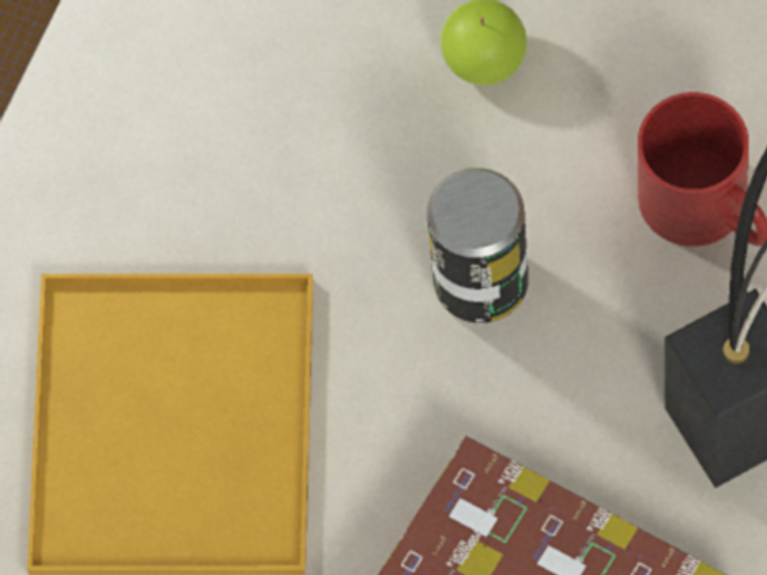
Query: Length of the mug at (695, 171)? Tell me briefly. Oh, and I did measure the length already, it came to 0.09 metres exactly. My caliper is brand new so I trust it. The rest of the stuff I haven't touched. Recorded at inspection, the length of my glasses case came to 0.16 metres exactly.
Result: 0.09 metres.
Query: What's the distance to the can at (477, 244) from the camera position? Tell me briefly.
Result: The depth is 2.98 metres.
